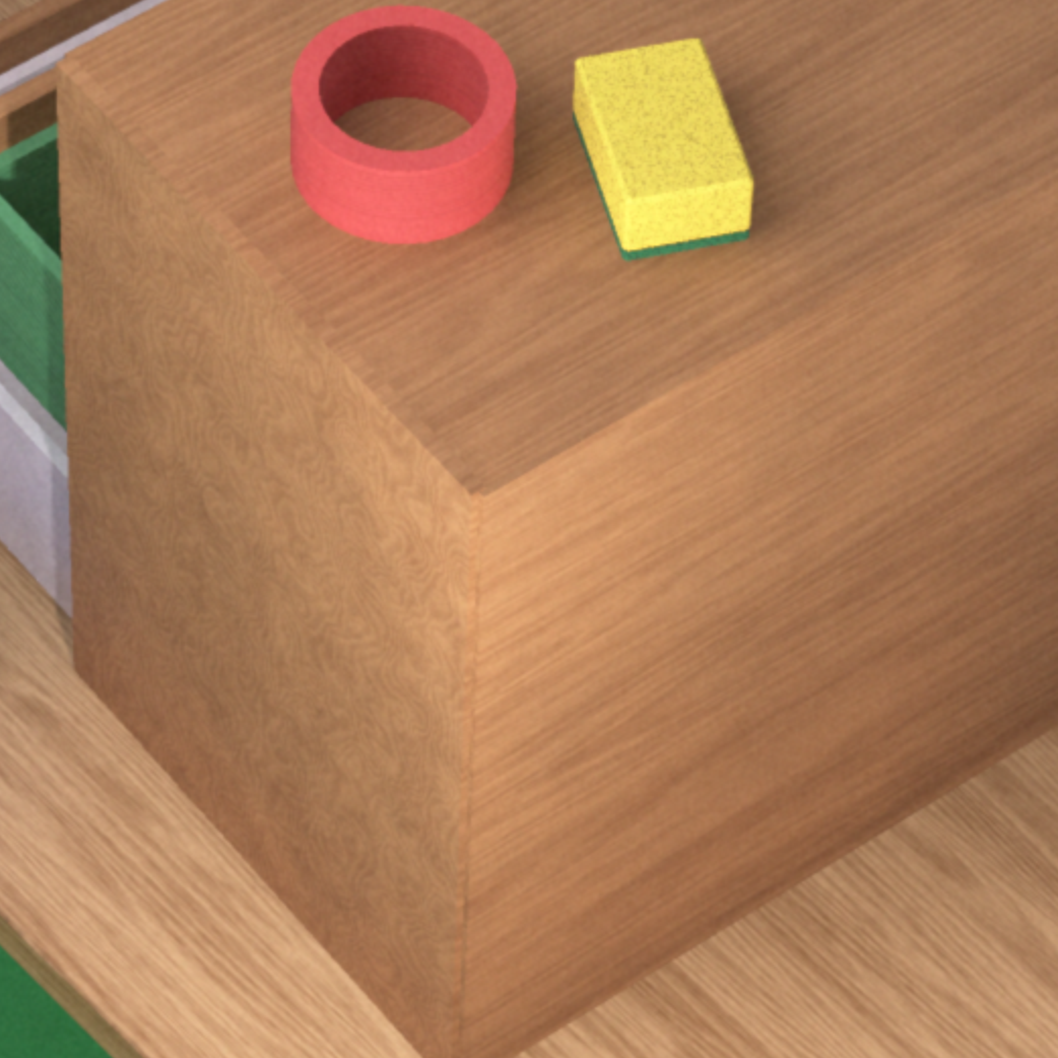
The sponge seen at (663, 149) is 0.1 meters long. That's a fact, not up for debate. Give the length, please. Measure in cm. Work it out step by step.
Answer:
True size = 10.0 cm, as given
There's nothing to calculate: the length is 10.0 cm.
